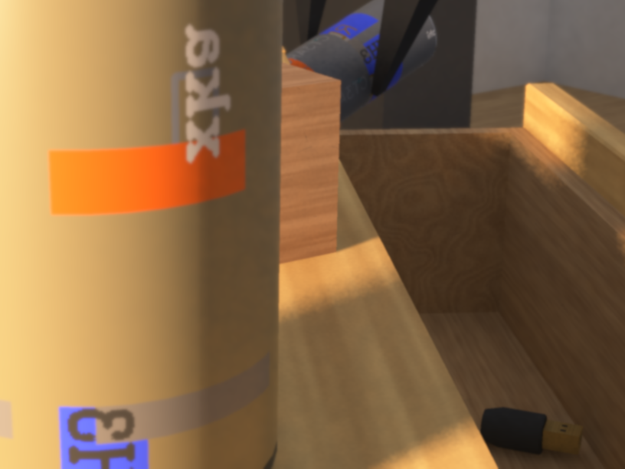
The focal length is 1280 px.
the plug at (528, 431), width Around 13 millimeters, I'd say.
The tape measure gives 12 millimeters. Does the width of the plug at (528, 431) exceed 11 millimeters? Yes.
